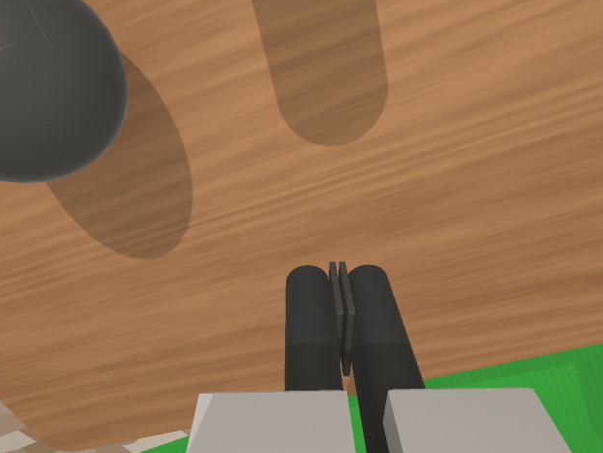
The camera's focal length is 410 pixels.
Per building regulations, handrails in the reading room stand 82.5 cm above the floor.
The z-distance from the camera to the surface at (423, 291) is 17.9 cm.
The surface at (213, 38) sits 13.3 cm from the camera.
